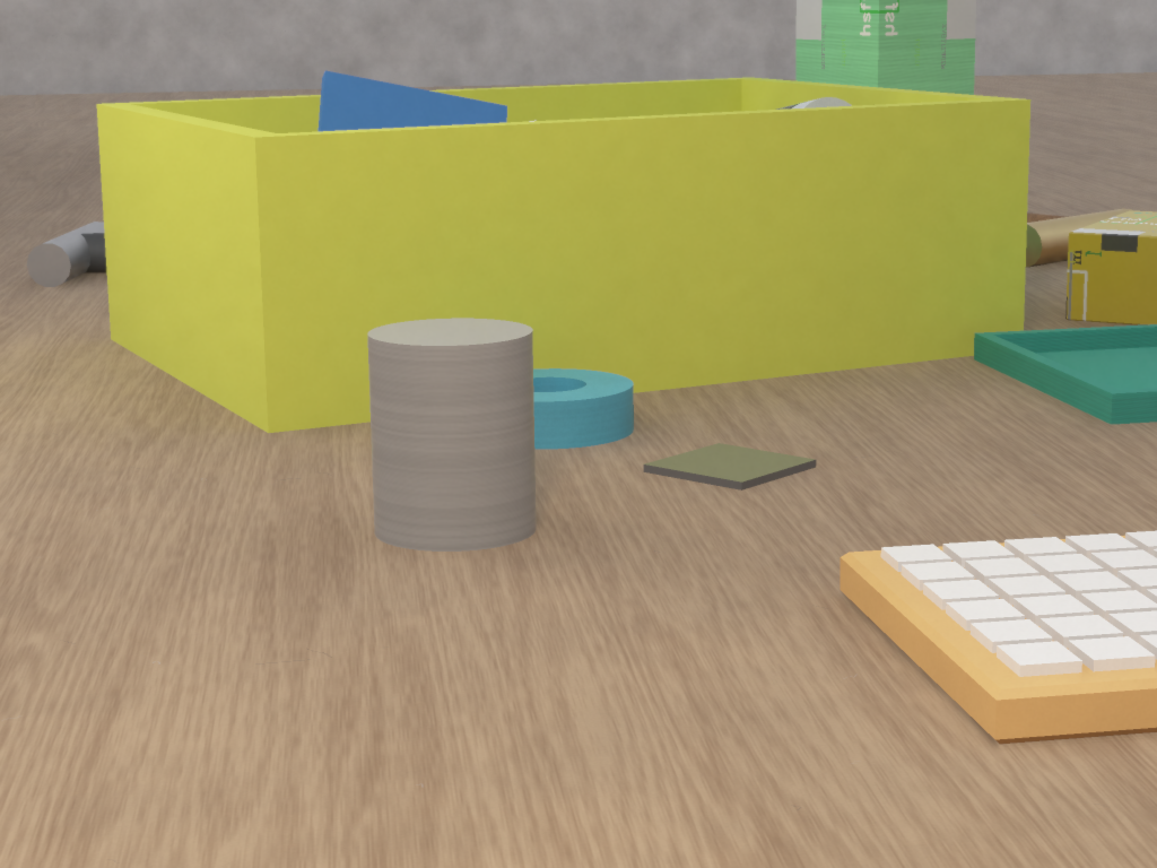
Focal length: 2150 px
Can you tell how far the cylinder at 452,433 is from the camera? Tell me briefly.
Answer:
Roughly 689 mm from the viewpoint.
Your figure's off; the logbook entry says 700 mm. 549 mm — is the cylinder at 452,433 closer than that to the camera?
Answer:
no
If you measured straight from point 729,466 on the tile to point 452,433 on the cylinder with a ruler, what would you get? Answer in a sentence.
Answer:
I get 147 mm.
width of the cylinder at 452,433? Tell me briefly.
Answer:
54 mm wide.
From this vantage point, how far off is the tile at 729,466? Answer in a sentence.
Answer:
It's 809 mm away.
